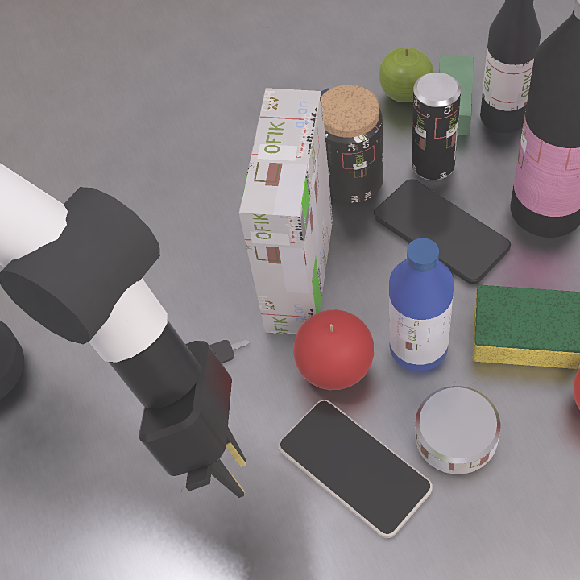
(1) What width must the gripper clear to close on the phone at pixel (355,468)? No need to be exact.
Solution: roughly 7 cm
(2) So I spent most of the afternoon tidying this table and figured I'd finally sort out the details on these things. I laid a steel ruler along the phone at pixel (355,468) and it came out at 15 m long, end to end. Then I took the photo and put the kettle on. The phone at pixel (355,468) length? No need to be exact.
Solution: Roughly 15 cm. The 15 m figure must have the wrong number or unit.
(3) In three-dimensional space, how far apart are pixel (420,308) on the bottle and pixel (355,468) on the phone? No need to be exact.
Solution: roughly 18 cm
